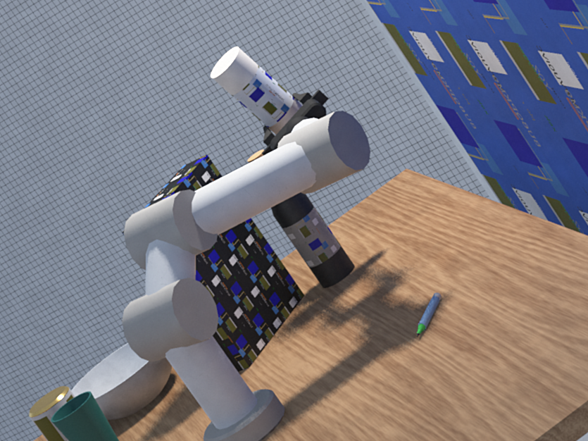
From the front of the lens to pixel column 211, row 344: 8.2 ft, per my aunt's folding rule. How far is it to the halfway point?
4.1 ft
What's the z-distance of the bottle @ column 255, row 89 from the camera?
about 9 ft
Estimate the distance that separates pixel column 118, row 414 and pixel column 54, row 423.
about 0.5 ft
